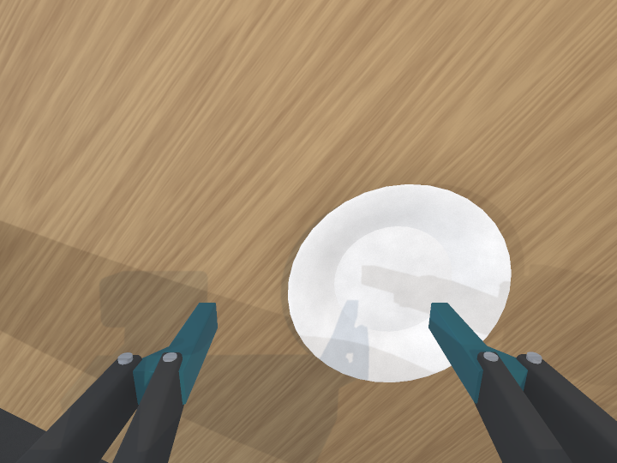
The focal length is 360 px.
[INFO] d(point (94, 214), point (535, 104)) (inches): 12.5
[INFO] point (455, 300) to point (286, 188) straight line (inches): 6.3
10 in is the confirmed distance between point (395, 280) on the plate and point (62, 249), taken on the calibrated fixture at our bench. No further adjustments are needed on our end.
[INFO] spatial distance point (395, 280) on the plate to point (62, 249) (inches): 10
